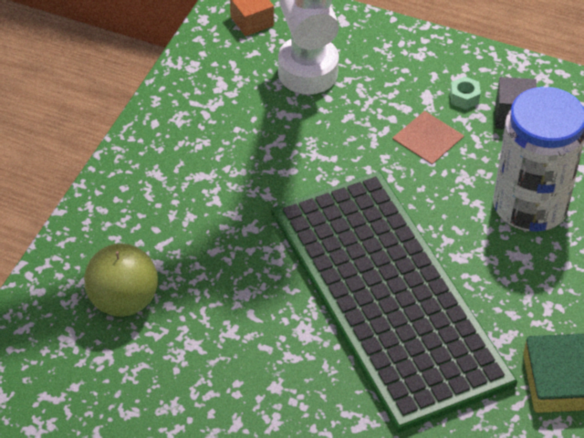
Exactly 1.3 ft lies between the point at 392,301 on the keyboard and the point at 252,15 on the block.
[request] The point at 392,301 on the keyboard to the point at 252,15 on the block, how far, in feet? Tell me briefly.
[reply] It's 1.3 ft, as stated.
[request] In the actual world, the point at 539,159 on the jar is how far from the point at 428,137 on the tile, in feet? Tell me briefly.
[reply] It comes to 0.6 ft.
